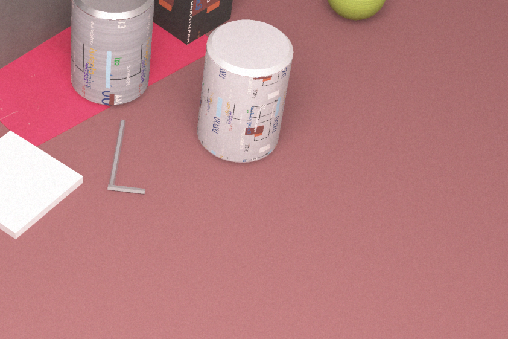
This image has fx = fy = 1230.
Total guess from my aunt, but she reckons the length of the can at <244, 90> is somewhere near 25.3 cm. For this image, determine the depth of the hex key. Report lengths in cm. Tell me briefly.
108.3 cm.
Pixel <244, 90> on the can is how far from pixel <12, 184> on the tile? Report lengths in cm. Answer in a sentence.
It's about 21.3 cm.
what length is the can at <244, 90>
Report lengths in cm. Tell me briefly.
About 12.5 cm.
